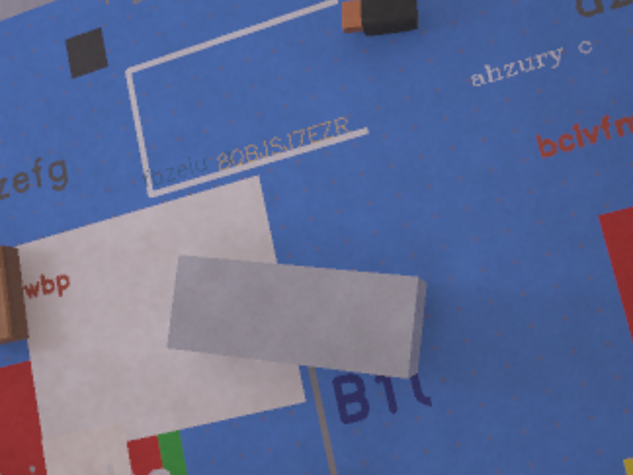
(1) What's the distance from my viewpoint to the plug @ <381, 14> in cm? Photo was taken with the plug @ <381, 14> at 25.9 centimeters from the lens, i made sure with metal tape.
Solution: The plug @ <381, 14> is at a depth of 25.9 centimeters.
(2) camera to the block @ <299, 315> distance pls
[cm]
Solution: Along the camera's viewing axis, the block @ <299, 315> is 22.9 centimeters out.
